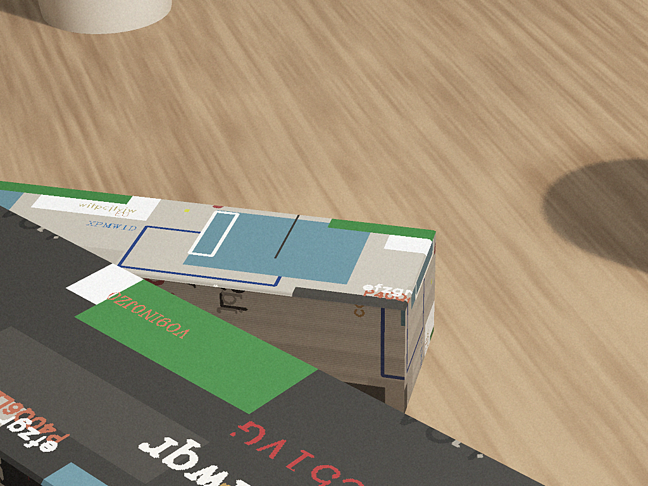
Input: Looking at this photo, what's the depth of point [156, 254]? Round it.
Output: Along the camera's viewing axis, point [156, 254] is 46 centimetres out.
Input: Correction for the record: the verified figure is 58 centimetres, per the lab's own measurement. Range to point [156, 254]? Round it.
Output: The camera depth at point [156, 254] is 58 centimetres.
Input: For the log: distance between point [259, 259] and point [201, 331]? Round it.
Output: A string stretched from point [259, 259] to point [201, 331] would measure 16 centimetres.
